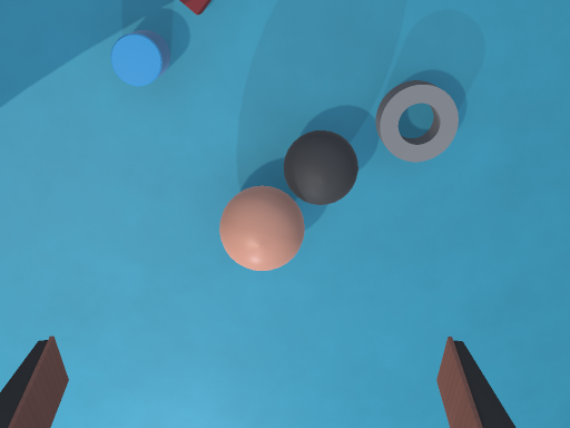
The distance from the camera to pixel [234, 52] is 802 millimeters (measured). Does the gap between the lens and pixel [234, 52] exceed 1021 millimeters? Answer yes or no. No.
